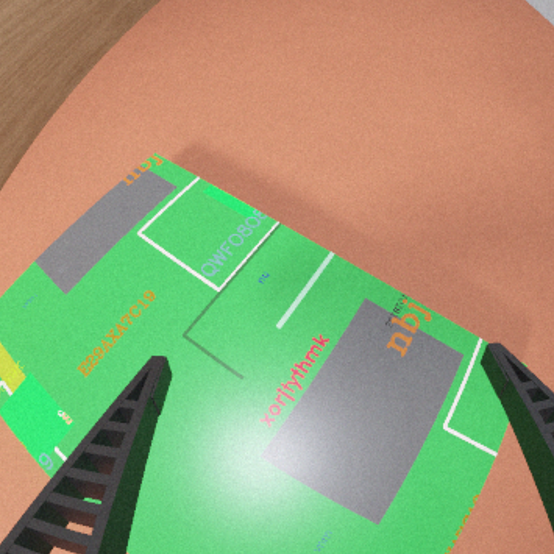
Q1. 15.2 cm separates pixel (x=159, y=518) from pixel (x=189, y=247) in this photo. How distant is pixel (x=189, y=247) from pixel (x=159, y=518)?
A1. 15.2 cm.

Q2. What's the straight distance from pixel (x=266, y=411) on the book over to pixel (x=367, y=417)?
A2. 5 cm.

